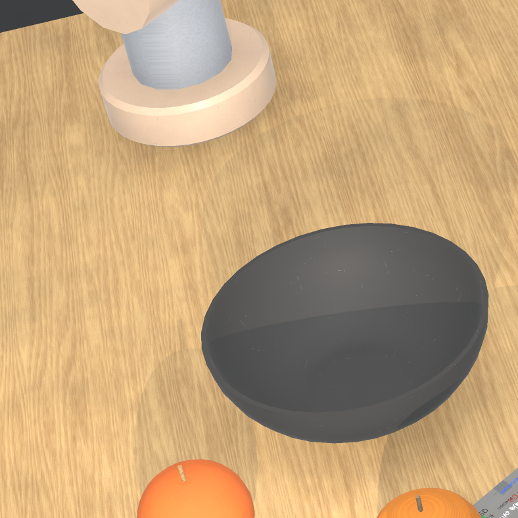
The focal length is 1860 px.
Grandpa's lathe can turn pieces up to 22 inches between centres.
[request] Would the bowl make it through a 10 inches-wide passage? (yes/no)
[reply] Yes.
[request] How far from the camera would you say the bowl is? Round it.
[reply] 46 inches.
